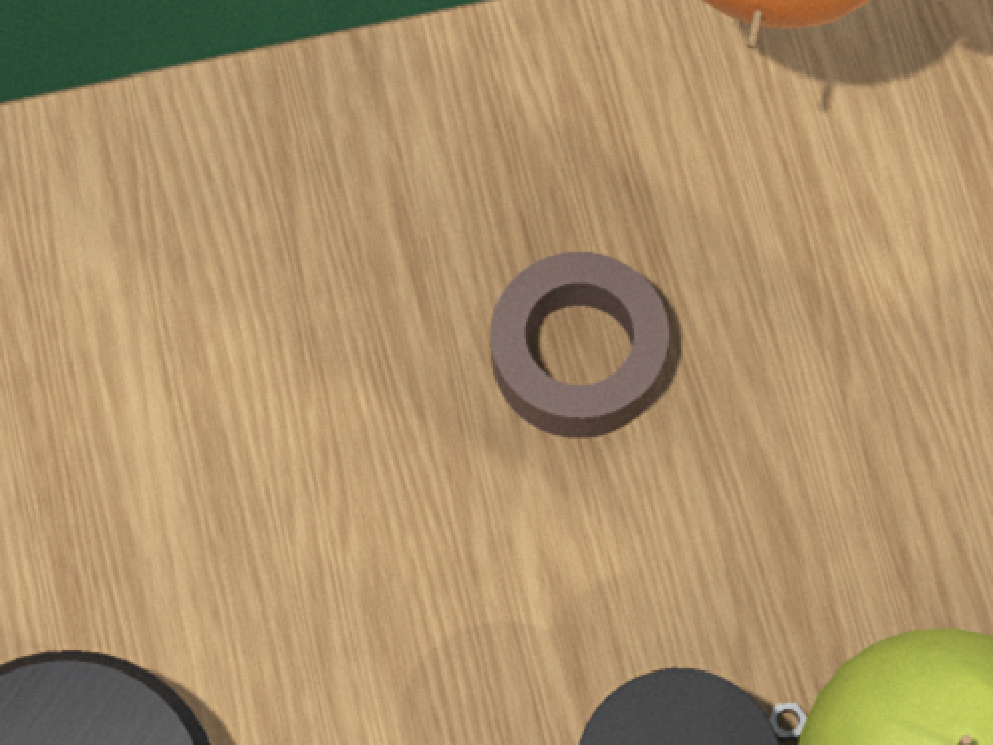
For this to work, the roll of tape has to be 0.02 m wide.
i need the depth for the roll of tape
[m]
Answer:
0.803 m
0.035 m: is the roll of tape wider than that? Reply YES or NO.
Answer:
YES
